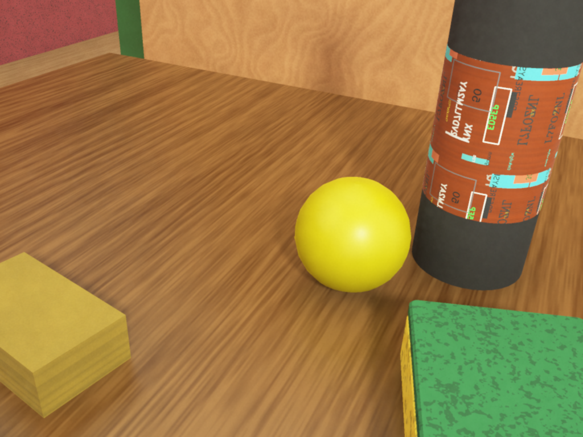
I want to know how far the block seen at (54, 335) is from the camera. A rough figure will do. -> 23 cm.
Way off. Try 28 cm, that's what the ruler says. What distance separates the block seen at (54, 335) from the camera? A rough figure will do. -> 28 cm.
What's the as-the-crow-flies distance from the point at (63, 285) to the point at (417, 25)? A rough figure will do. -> 56 cm.
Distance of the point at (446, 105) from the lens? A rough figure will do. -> 34 cm.
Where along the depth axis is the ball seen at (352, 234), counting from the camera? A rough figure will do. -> 32 cm.
